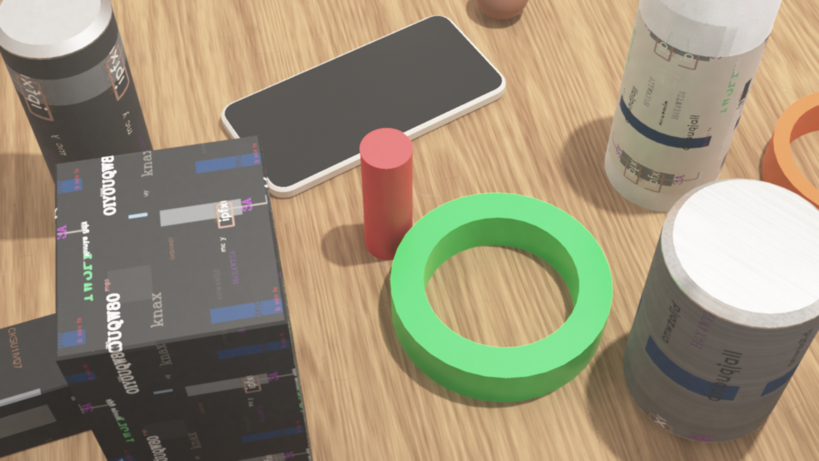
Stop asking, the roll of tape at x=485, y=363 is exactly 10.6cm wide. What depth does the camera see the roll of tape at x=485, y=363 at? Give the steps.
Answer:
Real size = 10.6 cm (given)
Opposite edges: (391, 297), (612, 297)
Size in the image = 612 - 391 = 221 px
Focal length ~ 1110 px
Distance = focal length * real size / size in the image = 1110 * 10.6 / 221 = 53.2 cm
